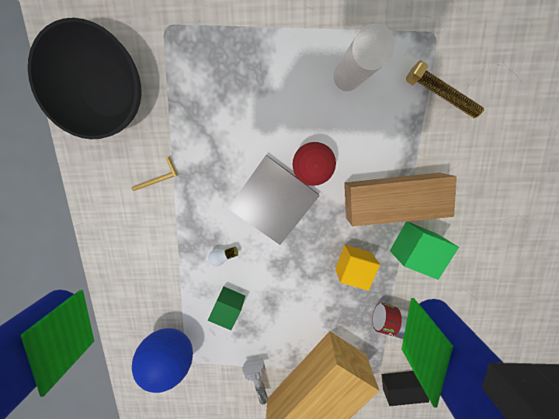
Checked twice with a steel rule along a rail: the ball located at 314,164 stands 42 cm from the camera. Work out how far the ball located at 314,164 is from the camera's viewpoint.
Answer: 42 cm
